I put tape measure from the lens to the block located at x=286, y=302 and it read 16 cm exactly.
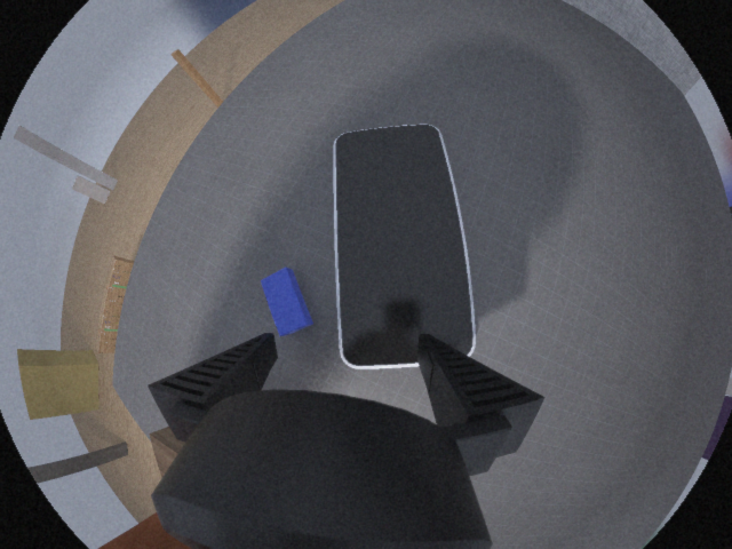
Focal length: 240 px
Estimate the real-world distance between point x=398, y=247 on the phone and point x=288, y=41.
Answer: 39.4 cm
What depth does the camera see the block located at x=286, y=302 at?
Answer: 16 cm
